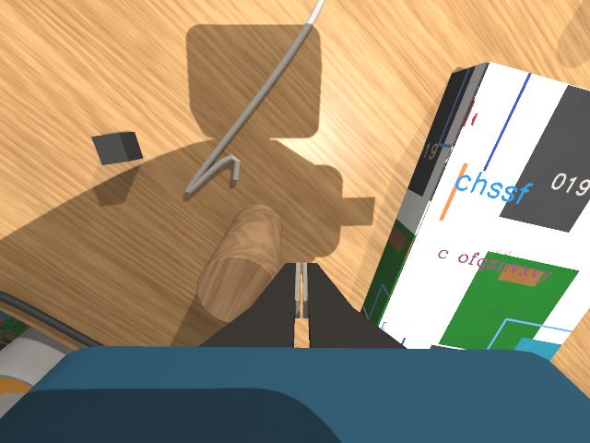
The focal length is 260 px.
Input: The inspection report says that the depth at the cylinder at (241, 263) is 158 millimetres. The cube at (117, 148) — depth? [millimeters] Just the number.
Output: 218
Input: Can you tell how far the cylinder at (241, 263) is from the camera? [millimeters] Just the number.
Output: 158
